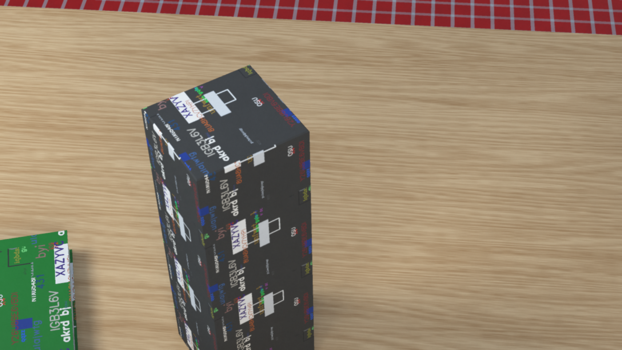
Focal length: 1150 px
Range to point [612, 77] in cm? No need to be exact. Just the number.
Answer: 101
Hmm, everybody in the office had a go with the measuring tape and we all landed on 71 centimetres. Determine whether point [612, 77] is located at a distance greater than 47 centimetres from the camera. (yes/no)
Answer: yes
